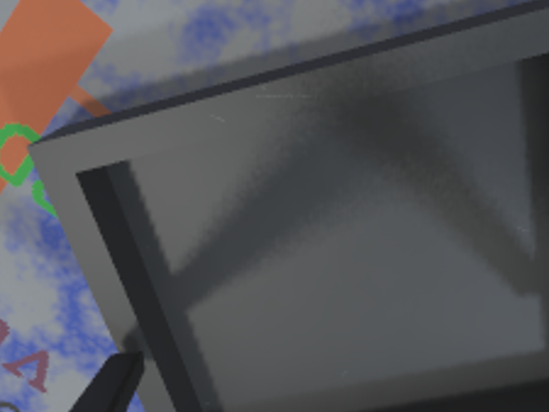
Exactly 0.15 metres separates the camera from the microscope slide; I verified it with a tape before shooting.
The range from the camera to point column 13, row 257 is 0.123 metres.
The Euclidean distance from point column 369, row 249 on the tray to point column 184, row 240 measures 0.037 metres.
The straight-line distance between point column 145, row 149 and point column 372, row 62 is 0.039 metres.
